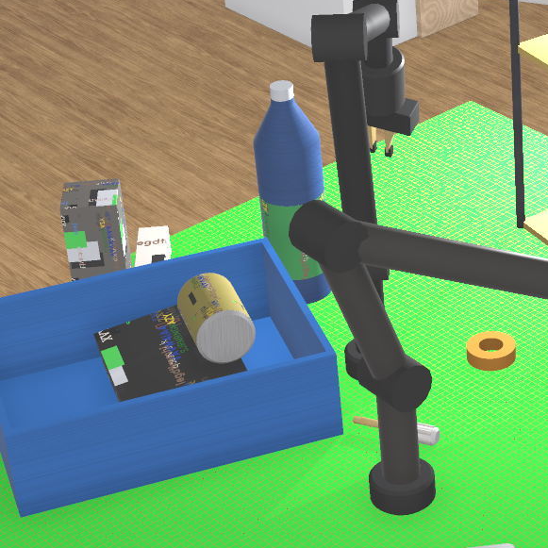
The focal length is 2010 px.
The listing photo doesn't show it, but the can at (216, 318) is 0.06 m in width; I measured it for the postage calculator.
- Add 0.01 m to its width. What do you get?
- 0.07 m
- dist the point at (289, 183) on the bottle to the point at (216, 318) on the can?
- 0.22 m
